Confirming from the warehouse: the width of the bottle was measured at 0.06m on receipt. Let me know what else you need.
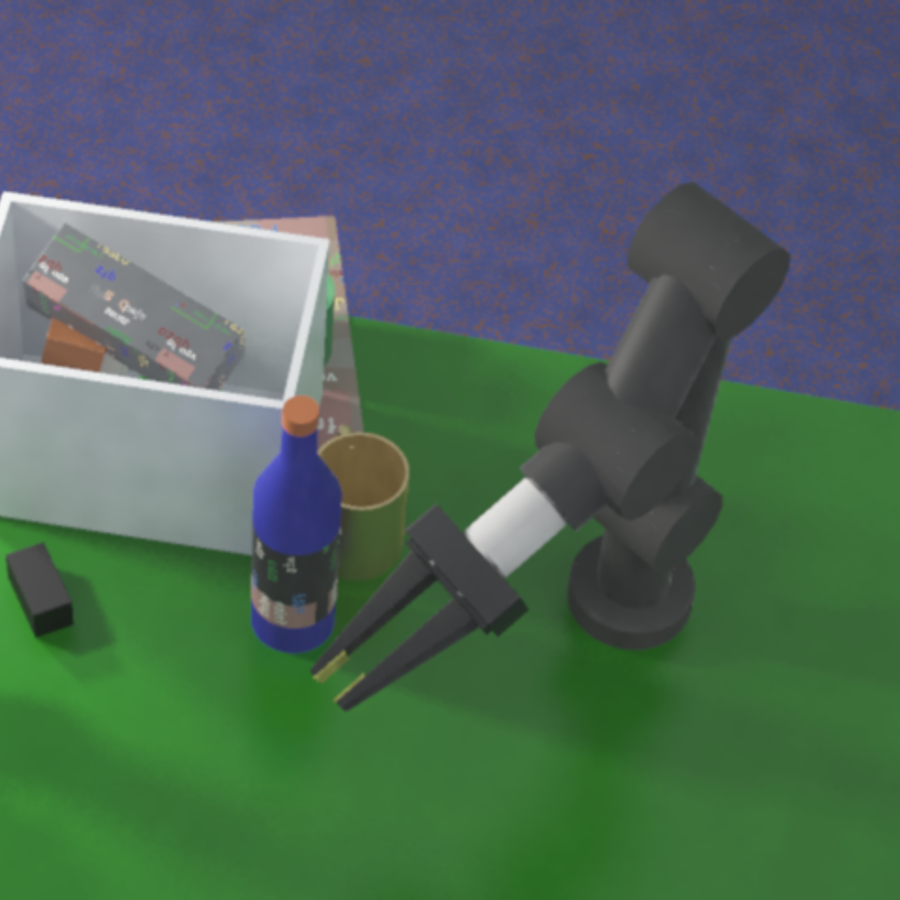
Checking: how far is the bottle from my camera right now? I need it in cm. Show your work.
Real span = 6.0 cm (as stated)
Edge pixels: (254, 522), (340, 525)
Apparent span = sqrt((340 - 254)^2 + (525 - 522)^2) = 86 px
Focal length: about 2770 px
Depth = focal length * real span / apparent span = 2770 * 6.0 / 86 = 193.3 cm
